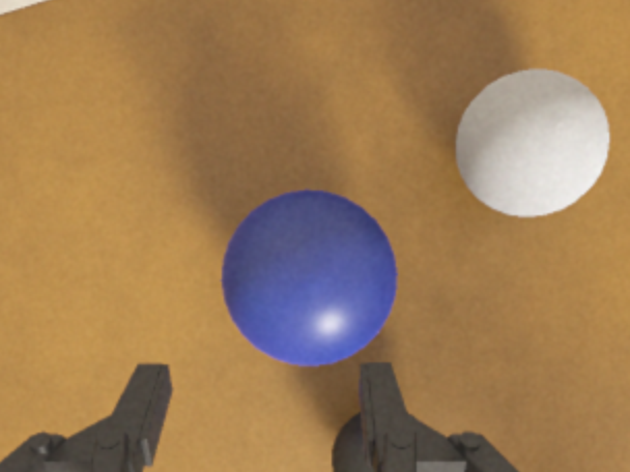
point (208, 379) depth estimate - 0.258 meters.
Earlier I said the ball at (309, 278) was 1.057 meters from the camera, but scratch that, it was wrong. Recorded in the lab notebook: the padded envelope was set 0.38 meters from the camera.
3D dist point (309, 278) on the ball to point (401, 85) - 0.116 meters.
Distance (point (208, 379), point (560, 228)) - 0.169 meters.
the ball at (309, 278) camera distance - 0.195 meters.
